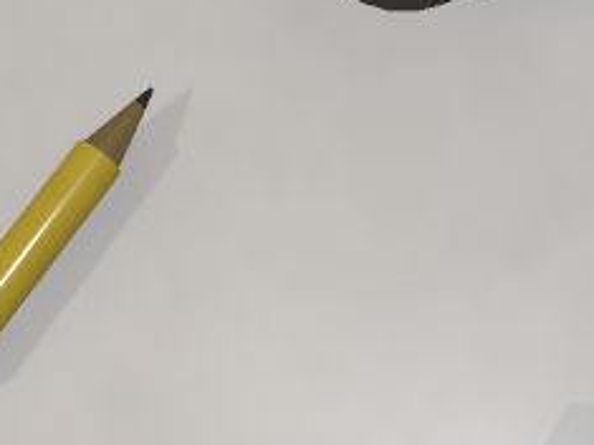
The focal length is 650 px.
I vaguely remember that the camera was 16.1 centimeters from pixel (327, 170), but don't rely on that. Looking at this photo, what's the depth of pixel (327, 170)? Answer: approx. 18.9 centimeters
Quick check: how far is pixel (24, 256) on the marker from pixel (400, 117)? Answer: approx. 11.1 centimeters
